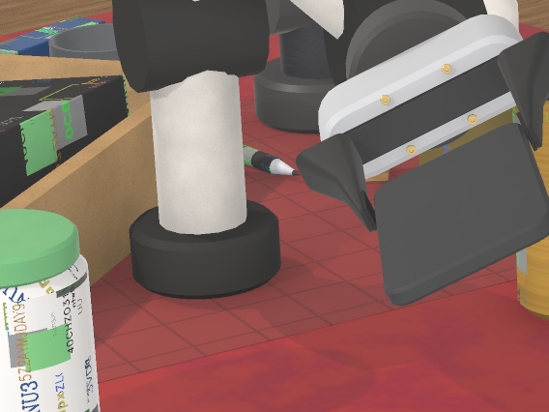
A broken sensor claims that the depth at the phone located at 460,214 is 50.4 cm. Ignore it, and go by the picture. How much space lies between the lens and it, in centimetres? about 107.8 cm
